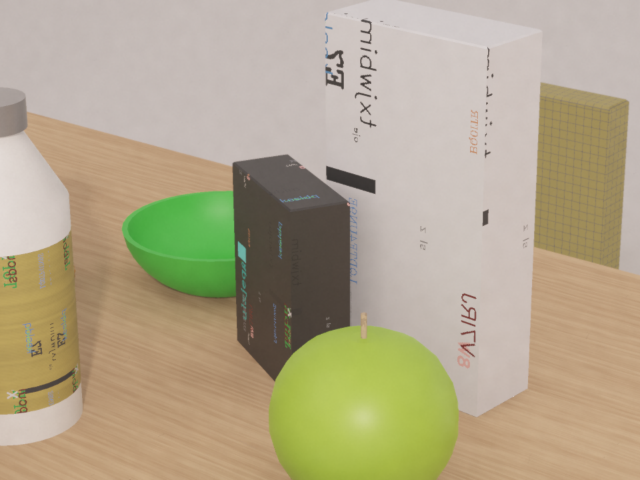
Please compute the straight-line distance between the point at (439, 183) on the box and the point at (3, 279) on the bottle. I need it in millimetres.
That's roughly 189 mm.
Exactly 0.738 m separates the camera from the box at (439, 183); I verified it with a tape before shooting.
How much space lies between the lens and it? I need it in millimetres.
That's 738 mm.
